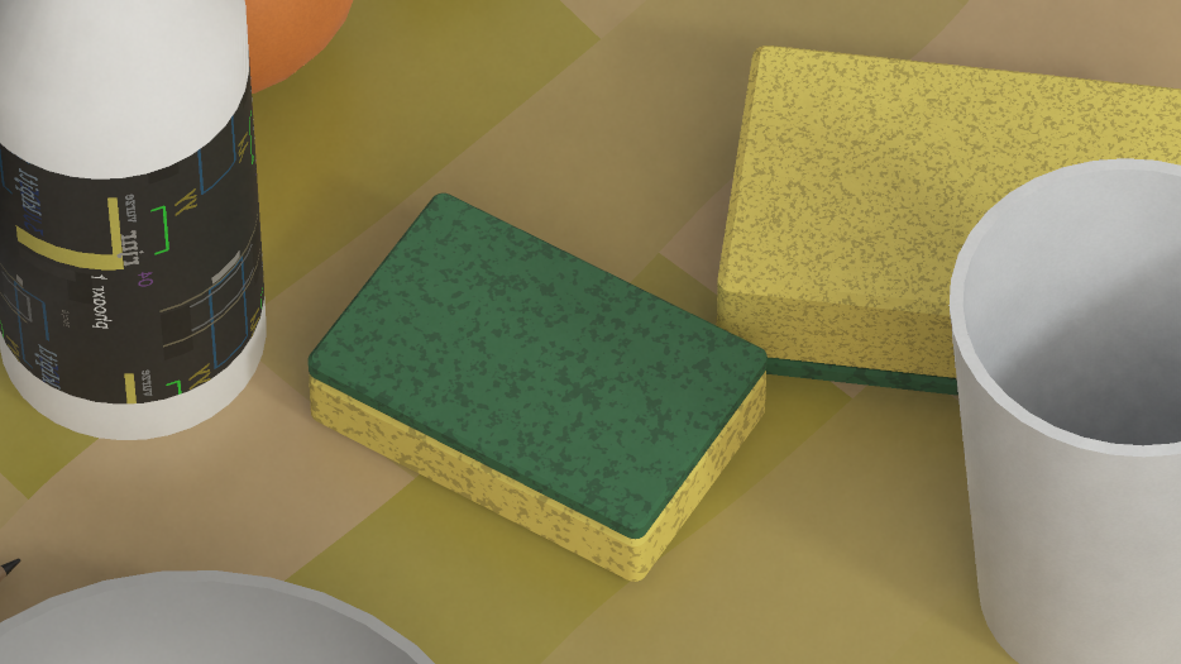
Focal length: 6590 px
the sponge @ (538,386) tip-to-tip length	0.1 metres
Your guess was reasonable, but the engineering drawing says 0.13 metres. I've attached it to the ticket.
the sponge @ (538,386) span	0.13 metres
